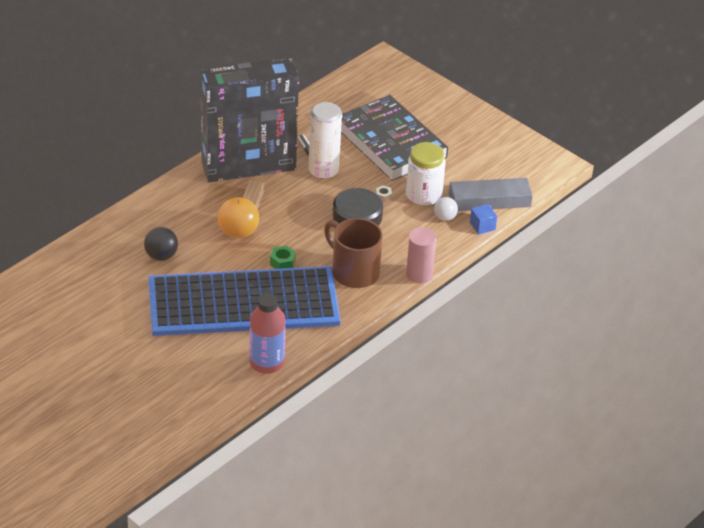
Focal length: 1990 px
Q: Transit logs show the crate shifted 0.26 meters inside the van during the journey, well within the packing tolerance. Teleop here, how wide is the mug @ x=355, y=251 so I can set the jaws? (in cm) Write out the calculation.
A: Depth ≈ 322.0 cm
Endpoints: (333, 255), (380, 250)
Apparent size = √((380 - 333)² + (255 - 250)²) = 47 px
Actual size = depth · apparent size / focal length = 322.0 · 47 / 1990 = 7.6 cm
